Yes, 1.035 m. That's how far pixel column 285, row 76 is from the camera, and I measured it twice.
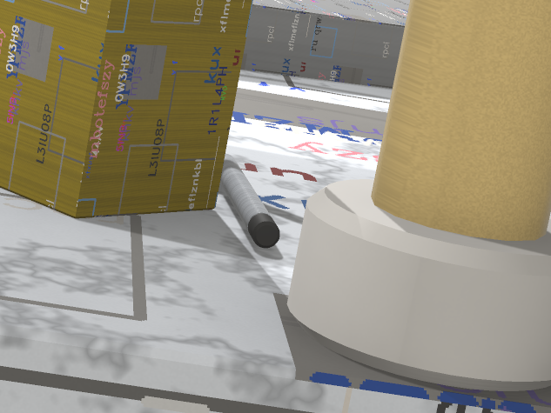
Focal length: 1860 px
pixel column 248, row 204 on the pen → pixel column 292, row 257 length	0.037 m.
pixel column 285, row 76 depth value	1.035 m.
